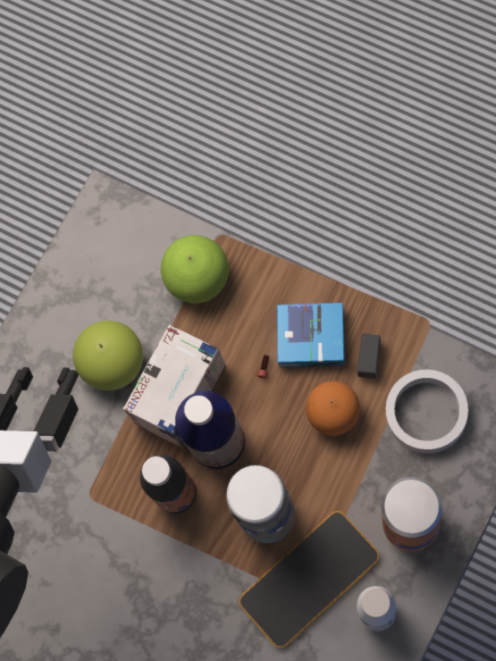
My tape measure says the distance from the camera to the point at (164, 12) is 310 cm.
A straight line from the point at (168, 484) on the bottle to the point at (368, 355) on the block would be 31 cm long.
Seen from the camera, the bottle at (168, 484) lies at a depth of 172 cm.
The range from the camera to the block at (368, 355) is 185 cm.
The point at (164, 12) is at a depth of 310 cm.
